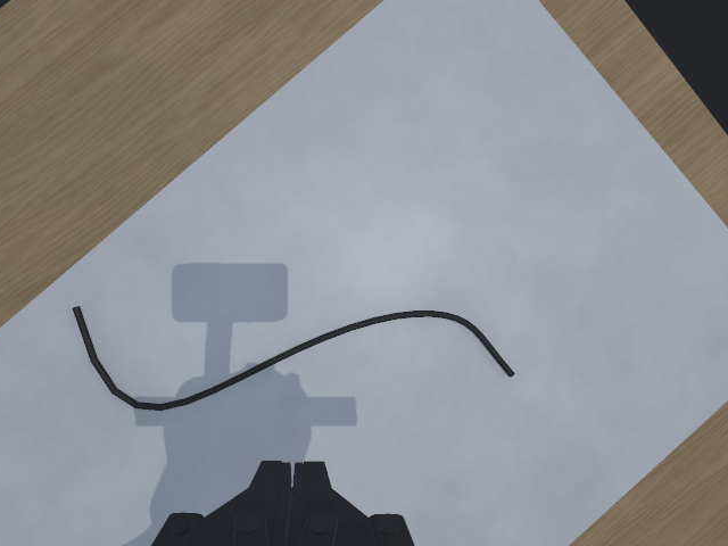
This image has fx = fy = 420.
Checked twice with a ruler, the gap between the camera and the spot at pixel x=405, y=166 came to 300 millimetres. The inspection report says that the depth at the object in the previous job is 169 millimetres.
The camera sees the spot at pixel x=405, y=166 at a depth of 300 millimetres.
